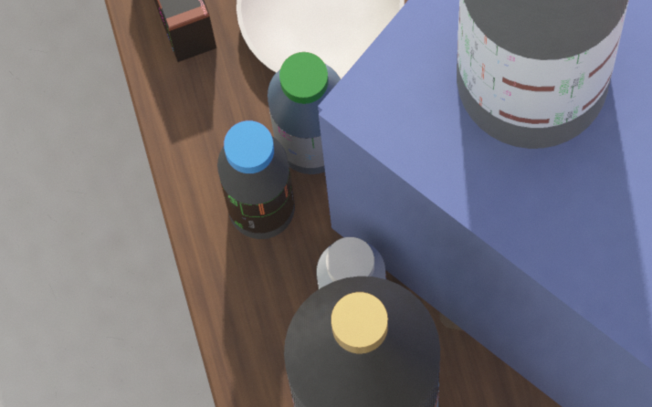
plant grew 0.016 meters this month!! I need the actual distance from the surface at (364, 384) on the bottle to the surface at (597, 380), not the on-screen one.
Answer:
Taking depth into account, the surface at (364, 384) on the bottle and the surface at (597, 380) are 0.19 meters apart.
